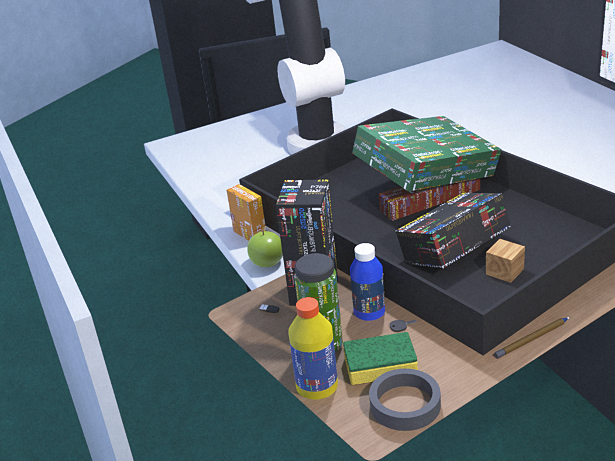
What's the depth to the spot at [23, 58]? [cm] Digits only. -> 452
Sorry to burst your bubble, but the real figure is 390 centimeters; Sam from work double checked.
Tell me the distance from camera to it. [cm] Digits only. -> 390
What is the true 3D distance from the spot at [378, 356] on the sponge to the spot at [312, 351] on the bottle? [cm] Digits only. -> 9.9
